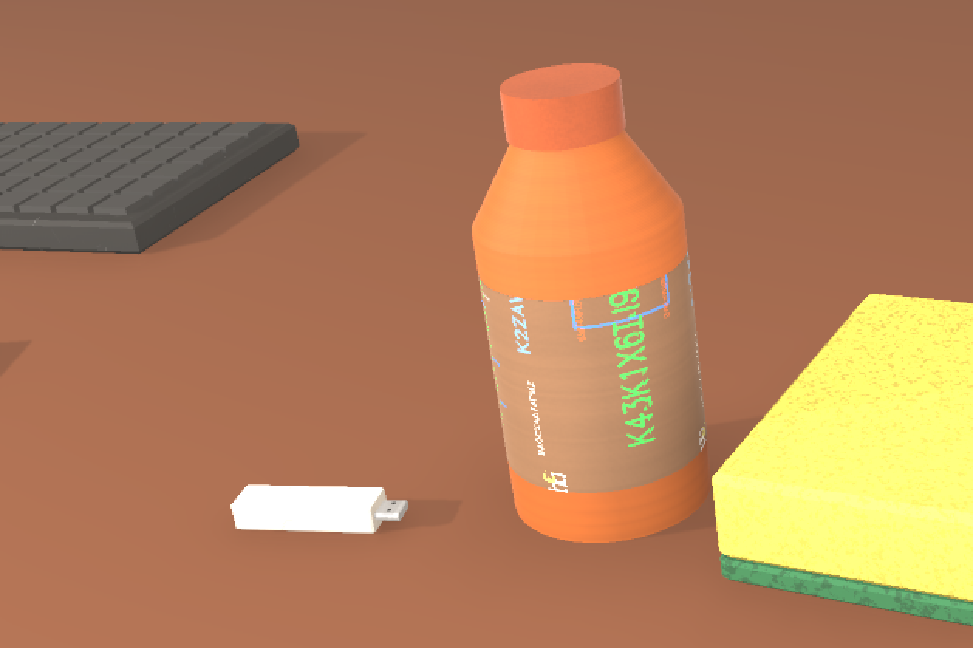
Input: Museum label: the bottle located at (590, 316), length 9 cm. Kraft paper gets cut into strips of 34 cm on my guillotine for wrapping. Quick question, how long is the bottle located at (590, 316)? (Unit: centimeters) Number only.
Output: 9
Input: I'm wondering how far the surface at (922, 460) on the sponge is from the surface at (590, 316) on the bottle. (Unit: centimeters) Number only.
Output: 6.4
